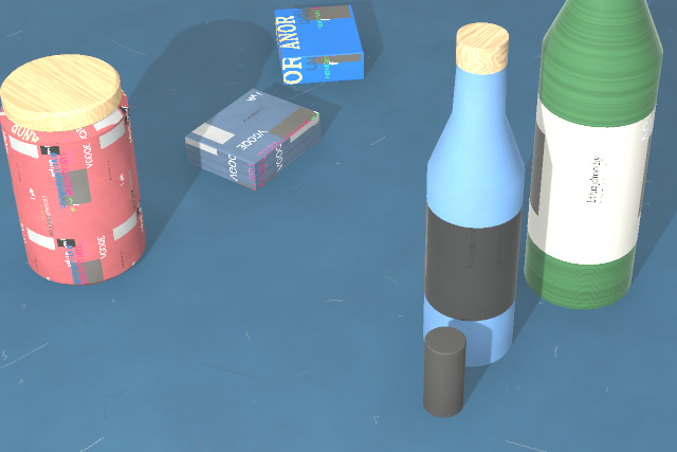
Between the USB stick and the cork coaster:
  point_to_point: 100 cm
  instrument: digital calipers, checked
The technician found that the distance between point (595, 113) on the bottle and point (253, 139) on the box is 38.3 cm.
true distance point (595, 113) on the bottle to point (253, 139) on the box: 38.3 cm.
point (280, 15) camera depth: 146.4 cm.
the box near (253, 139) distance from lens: 127.7 cm.
